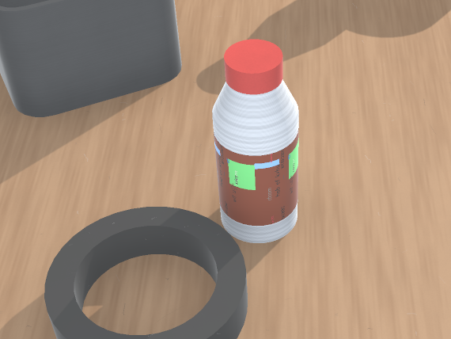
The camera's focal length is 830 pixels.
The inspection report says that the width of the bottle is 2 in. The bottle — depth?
19.3 in.
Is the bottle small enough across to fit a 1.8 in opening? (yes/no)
no
